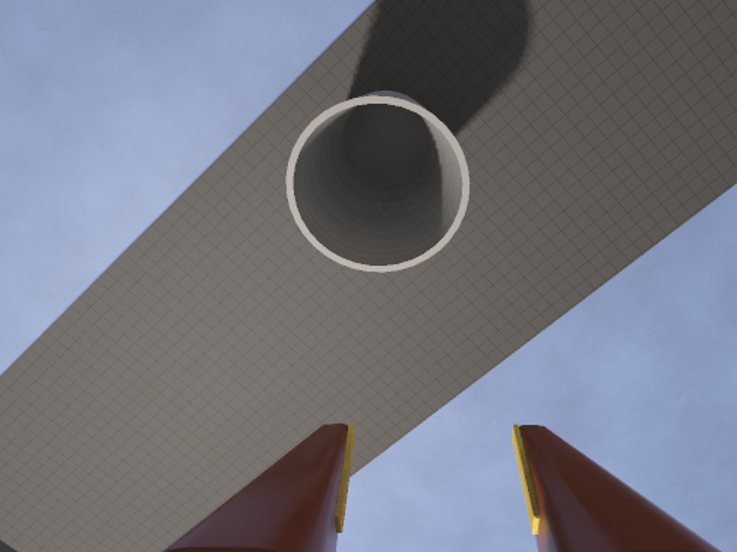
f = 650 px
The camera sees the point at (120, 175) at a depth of 37.5 cm.
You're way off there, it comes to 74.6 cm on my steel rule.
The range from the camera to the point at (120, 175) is 74.6 cm.
